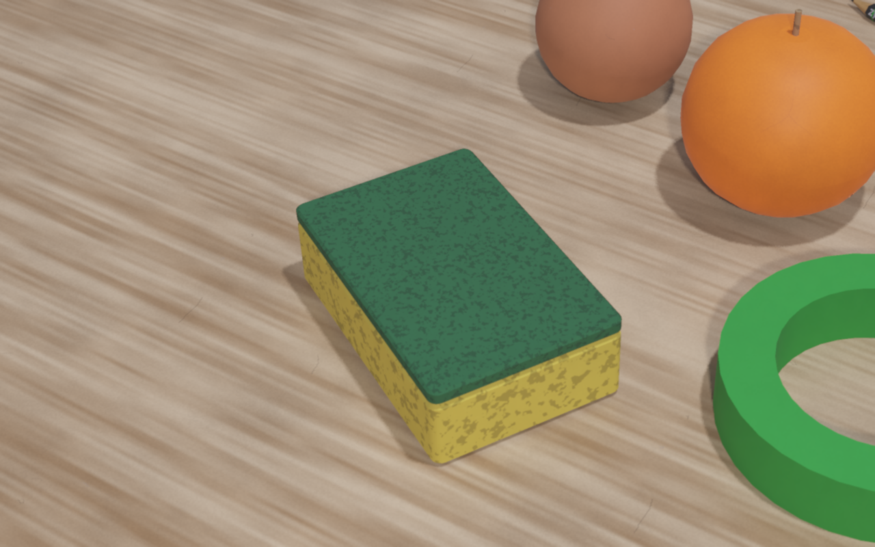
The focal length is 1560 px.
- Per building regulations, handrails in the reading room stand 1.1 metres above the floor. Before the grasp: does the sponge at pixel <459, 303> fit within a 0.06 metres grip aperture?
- no
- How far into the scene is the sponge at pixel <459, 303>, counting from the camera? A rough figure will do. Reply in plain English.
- Estimated at 0.53 metres.
